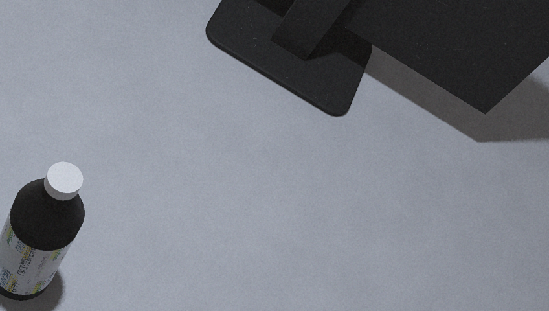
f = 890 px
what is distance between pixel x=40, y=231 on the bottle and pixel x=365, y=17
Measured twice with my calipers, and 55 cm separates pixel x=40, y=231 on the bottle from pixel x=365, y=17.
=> 55 cm
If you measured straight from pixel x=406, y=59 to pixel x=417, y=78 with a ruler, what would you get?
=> 12.4 cm
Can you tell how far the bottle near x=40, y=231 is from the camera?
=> 75.9 cm
